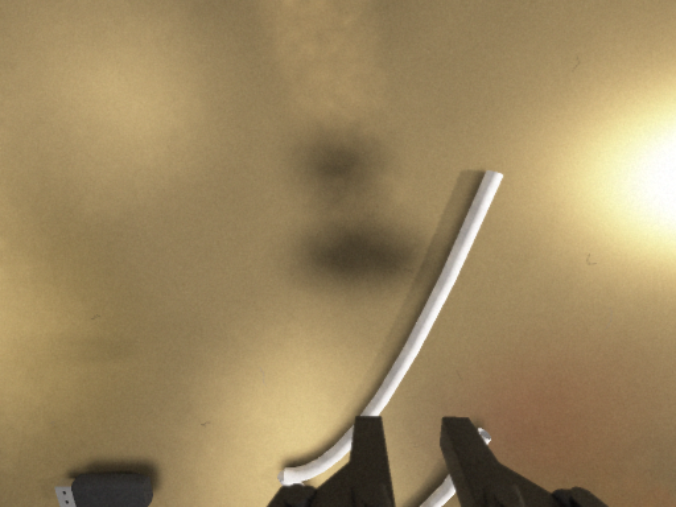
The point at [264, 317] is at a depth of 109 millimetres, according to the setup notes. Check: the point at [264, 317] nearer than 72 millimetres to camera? No
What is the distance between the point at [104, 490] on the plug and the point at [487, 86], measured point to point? 186 millimetres
